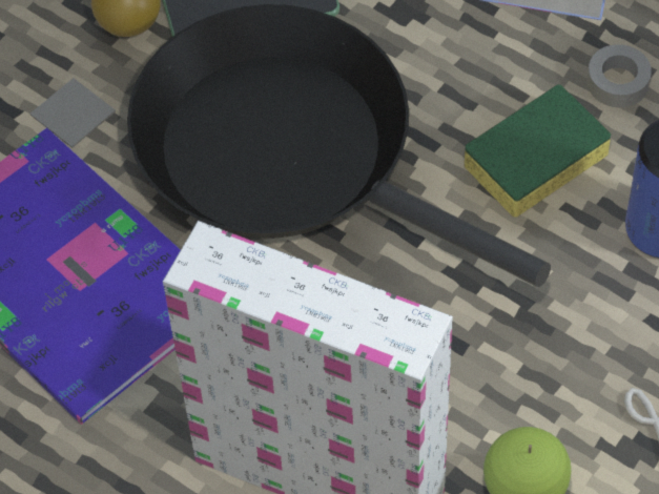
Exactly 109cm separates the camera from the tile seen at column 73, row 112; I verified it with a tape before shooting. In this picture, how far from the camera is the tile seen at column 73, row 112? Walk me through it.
Distance ≈ 109.0 cm, as given
No estimate is needed, so the answer is 109.0 cm.
